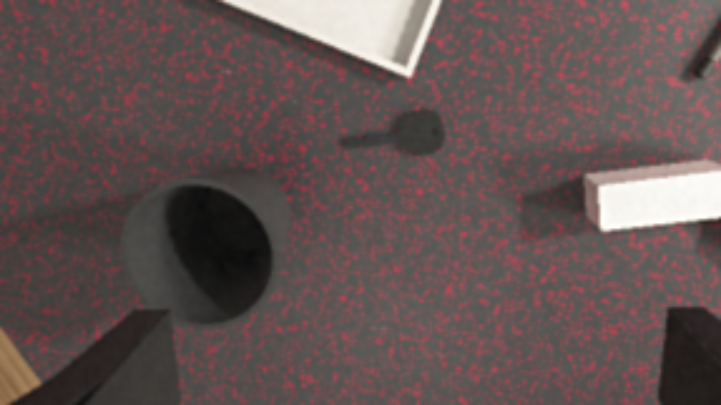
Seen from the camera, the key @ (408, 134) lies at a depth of 35.7 cm.
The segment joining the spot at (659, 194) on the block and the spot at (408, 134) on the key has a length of 14.5 cm.
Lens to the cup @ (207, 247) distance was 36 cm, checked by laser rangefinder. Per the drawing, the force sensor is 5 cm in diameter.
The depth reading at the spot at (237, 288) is 33.1 cm.
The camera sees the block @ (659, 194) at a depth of 31.5 cm.
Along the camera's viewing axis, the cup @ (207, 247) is 36 cm out.
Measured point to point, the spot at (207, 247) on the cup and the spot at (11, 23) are 16.5 cm apart.
